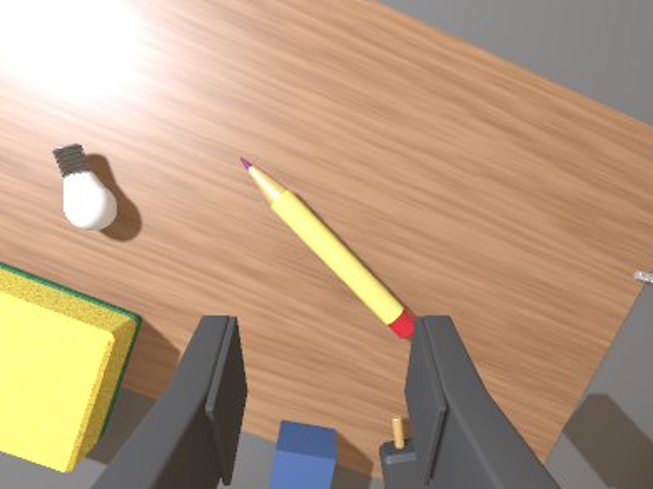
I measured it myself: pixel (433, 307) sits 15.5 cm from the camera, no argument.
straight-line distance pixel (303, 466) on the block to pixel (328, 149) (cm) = 10.3
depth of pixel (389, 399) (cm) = 15.9
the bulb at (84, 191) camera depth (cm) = 13.7
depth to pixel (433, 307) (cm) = 15.5
